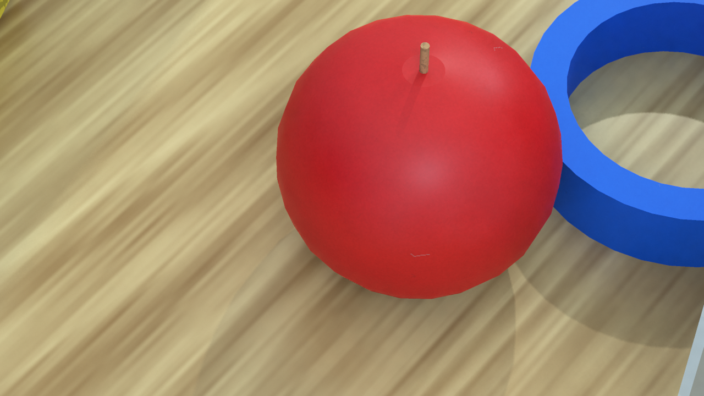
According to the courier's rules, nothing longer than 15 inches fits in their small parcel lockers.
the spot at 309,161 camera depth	20 inches
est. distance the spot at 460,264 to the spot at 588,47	5 inches
